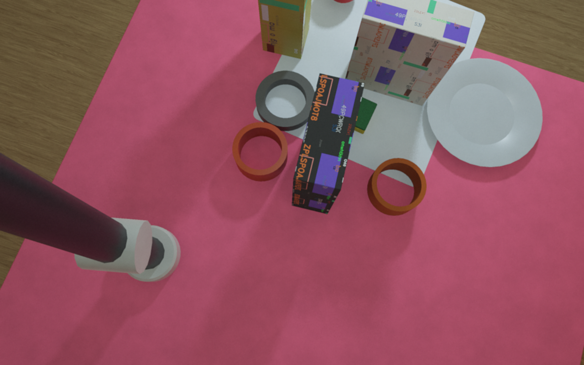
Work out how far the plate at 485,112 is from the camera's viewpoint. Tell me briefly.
In camera coordinates, the plate at 485,112 has a depth of 34.1 inches.
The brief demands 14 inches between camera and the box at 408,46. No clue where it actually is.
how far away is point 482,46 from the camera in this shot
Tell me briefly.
The range from the camera to point 482,46 is 71.4 inches.
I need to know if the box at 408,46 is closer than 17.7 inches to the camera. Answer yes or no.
No.
